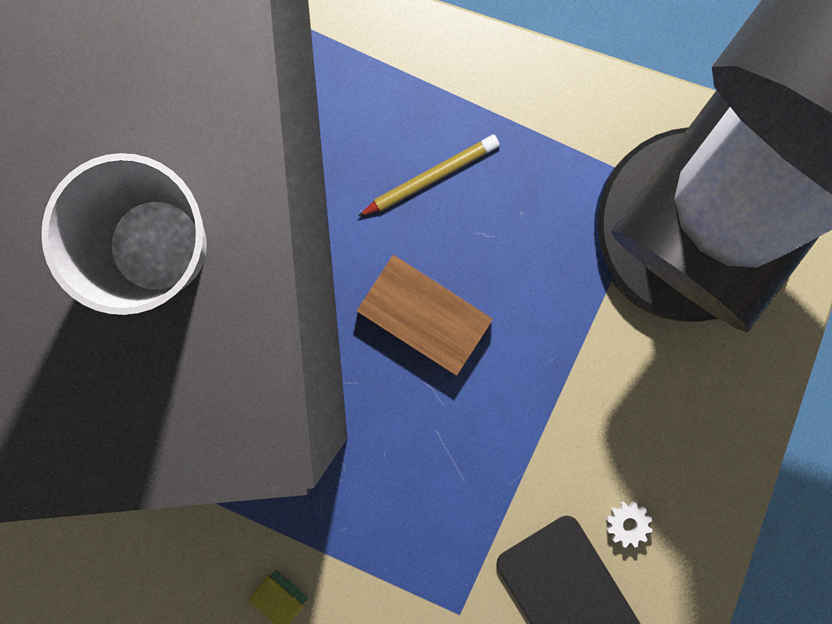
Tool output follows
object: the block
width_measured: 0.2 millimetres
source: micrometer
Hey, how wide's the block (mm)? Roughly 48 millimetres. The 0.2 millimetres figure must have the wrong number or unit.
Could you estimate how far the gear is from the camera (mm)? Approx. 1372 millimetres
